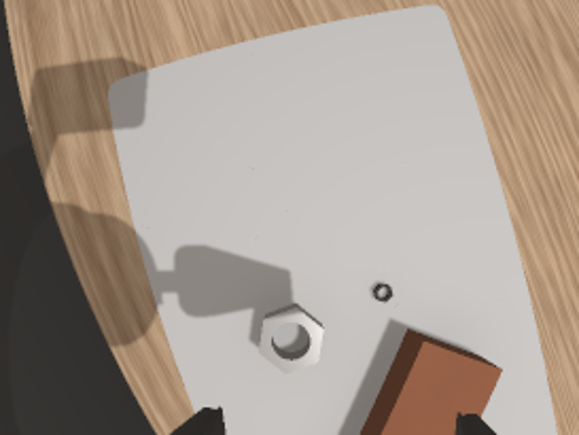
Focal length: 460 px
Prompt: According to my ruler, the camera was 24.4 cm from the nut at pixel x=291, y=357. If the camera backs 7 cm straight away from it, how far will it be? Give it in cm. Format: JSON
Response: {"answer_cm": 31.4}

